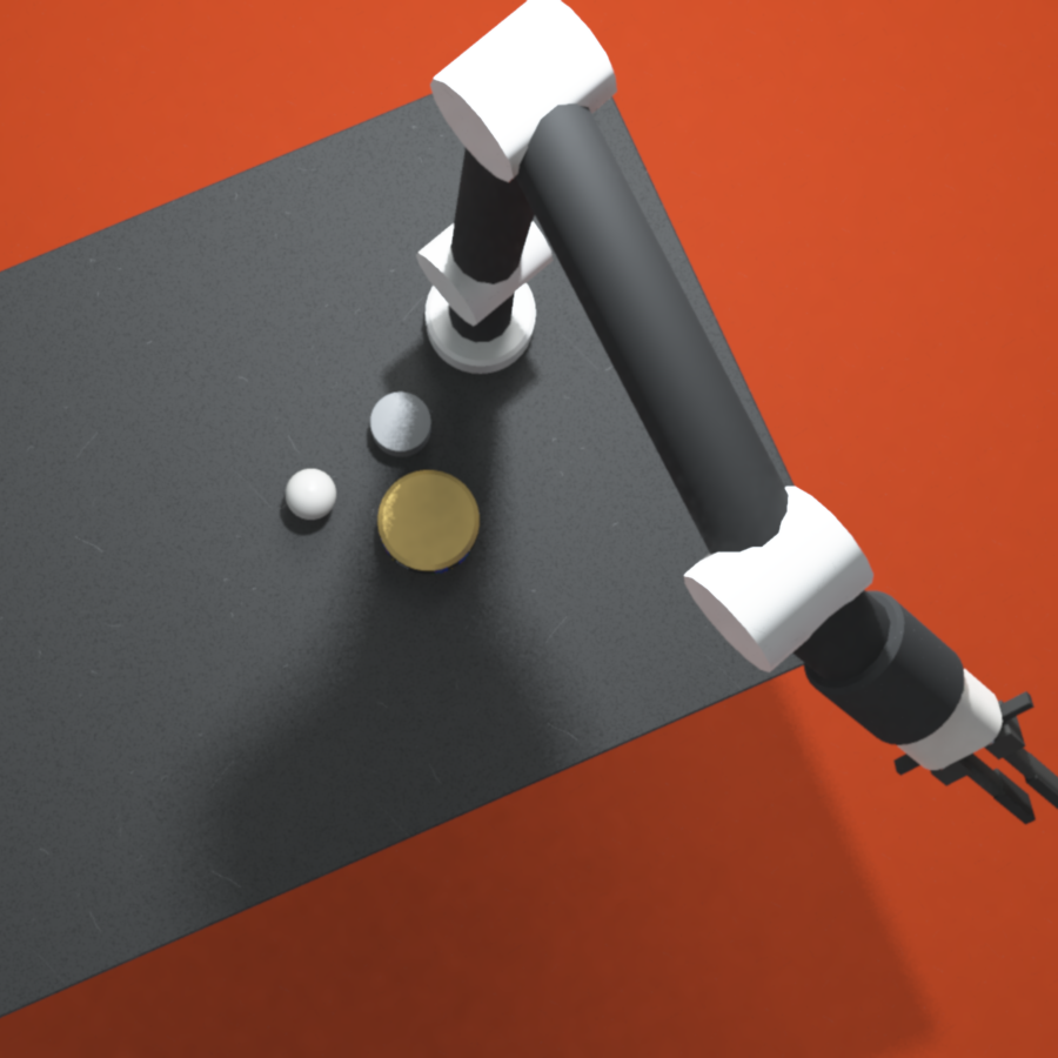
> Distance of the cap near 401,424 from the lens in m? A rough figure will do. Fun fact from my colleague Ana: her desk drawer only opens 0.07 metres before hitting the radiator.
1.6
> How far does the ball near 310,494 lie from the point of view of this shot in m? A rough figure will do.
1.5
